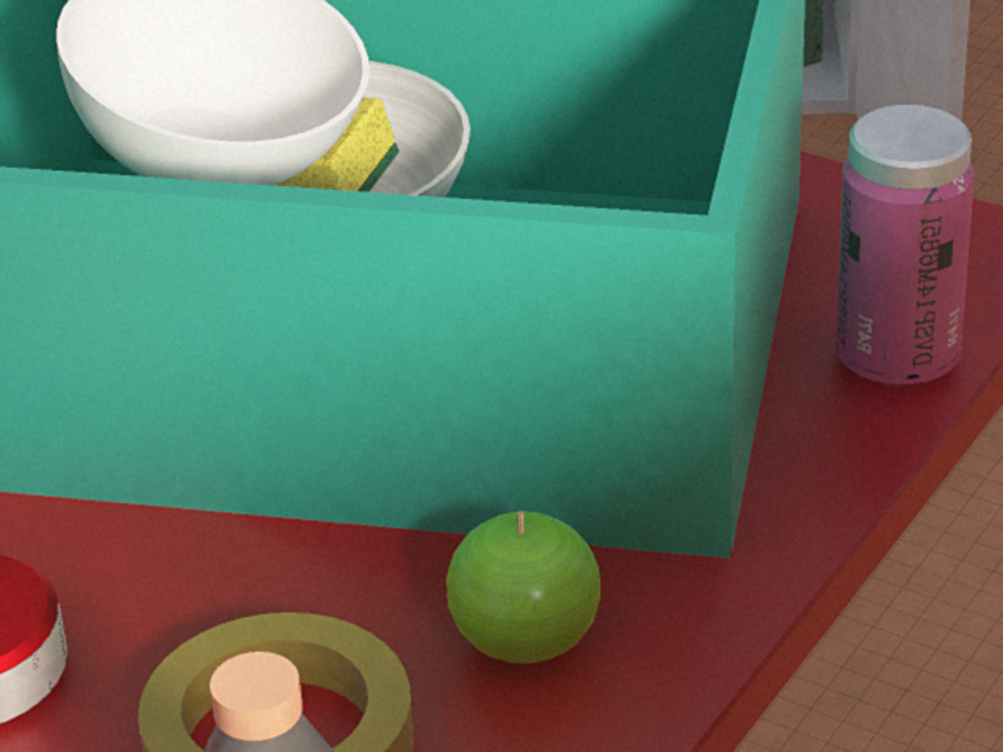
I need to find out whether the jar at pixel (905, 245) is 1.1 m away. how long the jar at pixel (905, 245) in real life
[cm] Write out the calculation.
Distance from the camera ≈ 126.4 cm
Opposite edges: (893, 386), (913, 105)
Size in the image = √((913 − 893)² + (386 − 105)²) = 282 px
Focal length ≈ 2690 px
Physical size = distance from the camera × size in the image ÷ focal length = 126.4 × 282 ÷ 2690 = 13.3 cm
